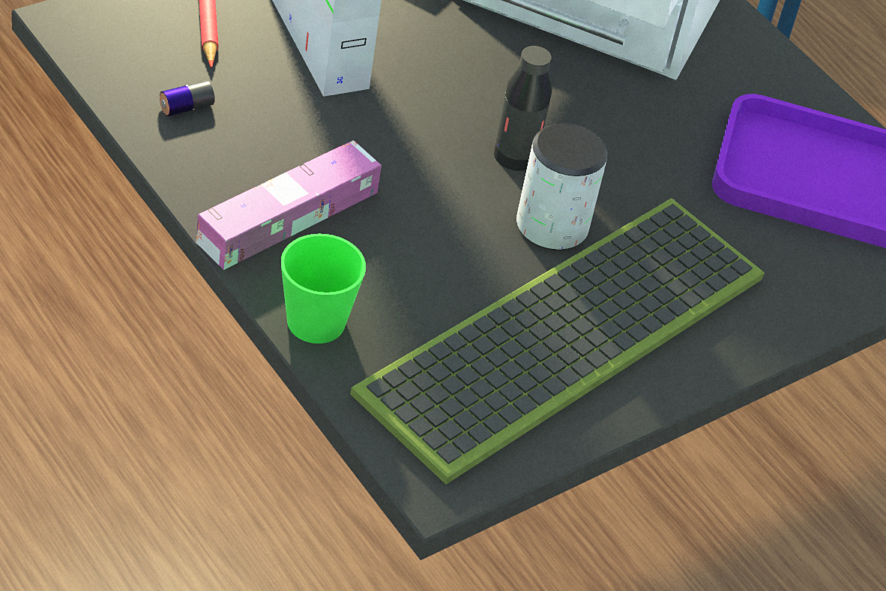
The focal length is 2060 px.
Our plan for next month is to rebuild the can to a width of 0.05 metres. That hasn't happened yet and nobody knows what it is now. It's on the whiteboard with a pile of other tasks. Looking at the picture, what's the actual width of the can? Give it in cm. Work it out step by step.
Depth ≈ 200.9 cm
Opposite edges: (524, 177), (597, 195)
Span in the image = √((597 - 524)² + (195 - 177)²) = 75 px
Actual span = depth · span in the image / focal length = 200.9 · 75 / 2060 = 7.3 cm
